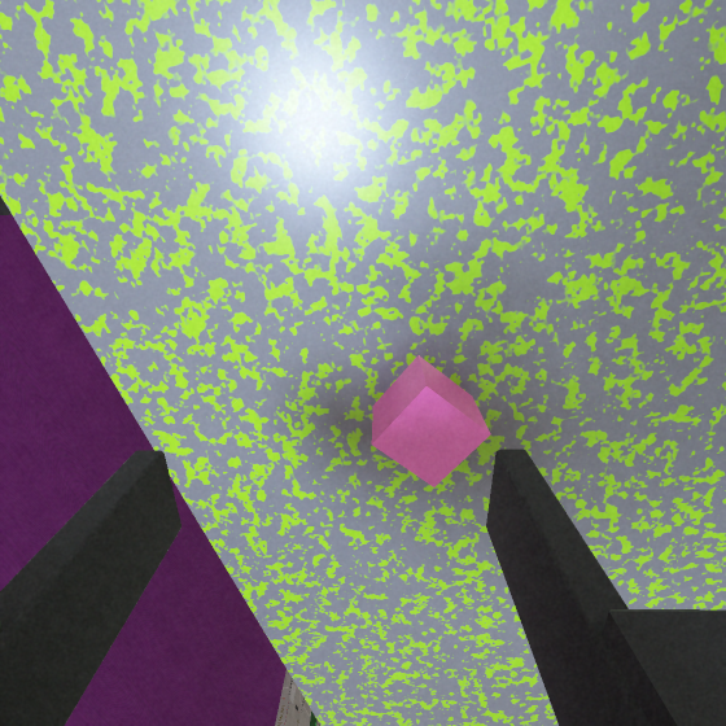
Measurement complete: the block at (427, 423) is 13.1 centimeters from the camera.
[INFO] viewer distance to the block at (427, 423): 13.1 centimeters
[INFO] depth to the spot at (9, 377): 37.3 centimeters
